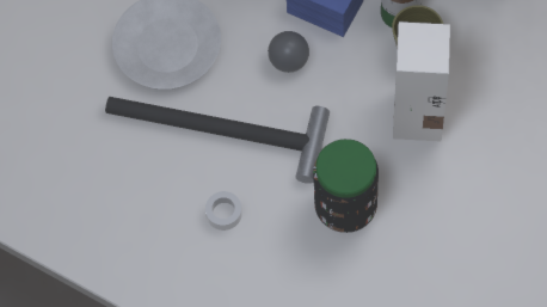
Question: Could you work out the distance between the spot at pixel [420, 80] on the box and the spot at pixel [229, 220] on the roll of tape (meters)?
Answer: 0.34 m

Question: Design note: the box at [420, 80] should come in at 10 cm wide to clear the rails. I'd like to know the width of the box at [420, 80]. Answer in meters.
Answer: 0.07 m

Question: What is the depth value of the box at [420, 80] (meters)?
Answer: 2.4 m

